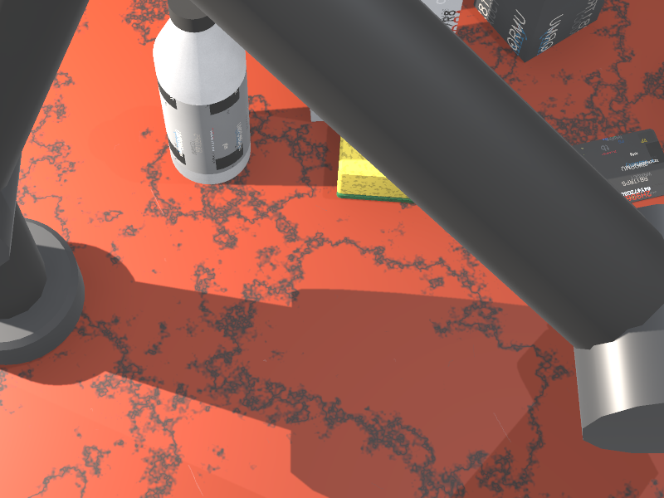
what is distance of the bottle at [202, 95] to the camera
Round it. 73 cm, roughly.
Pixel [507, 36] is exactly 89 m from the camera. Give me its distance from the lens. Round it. That 89 m doesn't fit this picture. I'd estimate 89 cm.
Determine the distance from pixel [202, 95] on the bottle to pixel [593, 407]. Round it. Straight line: 37 cm.
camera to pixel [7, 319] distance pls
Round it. Pixel [7, 319] sits about 75 cm away.
